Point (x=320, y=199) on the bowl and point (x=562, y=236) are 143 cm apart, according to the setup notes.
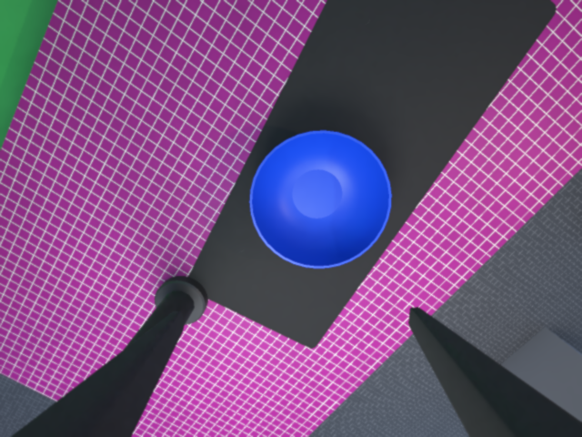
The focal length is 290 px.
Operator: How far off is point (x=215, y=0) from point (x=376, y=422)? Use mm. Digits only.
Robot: 2006
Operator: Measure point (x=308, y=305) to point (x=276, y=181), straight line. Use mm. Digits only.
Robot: 235
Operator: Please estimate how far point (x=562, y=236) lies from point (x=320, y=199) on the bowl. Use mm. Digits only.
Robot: 1430
